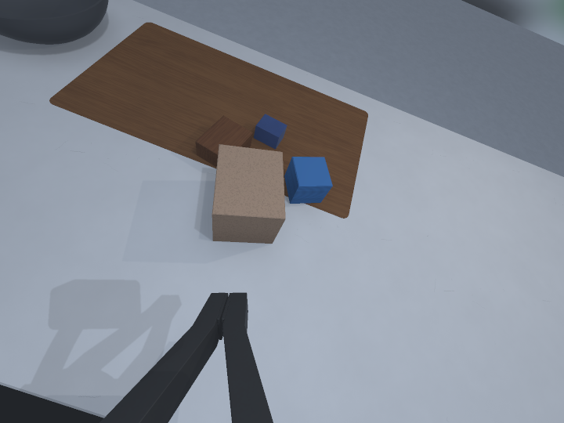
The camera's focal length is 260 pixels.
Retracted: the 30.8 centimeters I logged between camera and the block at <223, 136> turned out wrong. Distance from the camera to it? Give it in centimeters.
34.4

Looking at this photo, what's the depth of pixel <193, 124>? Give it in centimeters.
38

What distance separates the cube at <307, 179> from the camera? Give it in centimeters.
32.1

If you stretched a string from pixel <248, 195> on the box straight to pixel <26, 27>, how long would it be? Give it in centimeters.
36.7

